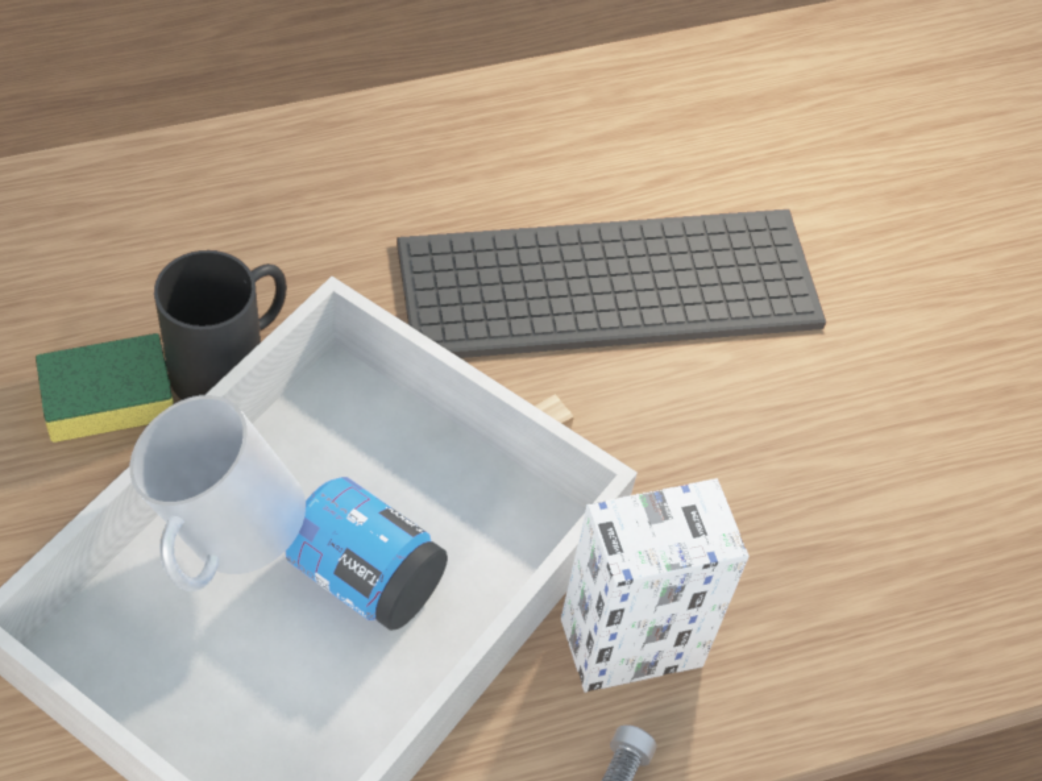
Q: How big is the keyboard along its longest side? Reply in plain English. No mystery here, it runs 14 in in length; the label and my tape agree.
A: 14 in.
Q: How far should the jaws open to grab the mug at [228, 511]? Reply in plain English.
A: 3.9 in wide.
